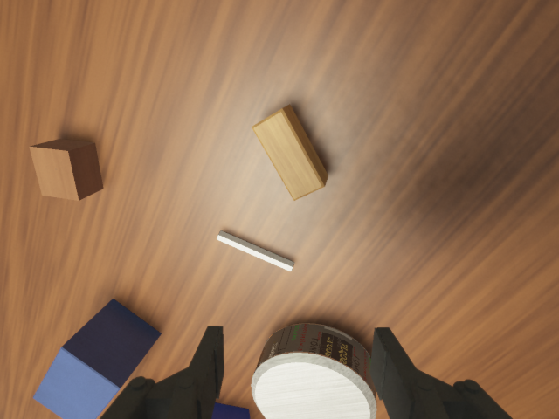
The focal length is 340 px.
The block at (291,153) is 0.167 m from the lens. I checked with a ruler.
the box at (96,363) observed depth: 0.228 m
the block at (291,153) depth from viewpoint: 0.167 m
